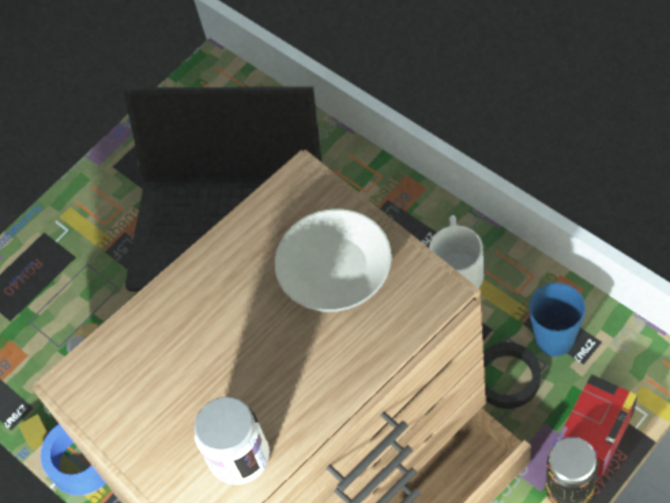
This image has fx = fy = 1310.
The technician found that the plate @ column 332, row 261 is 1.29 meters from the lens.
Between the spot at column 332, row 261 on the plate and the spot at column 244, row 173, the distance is 0.45 meters.
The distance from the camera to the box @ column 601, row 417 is 1.46 meters.
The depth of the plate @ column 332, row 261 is 1.29 meters.
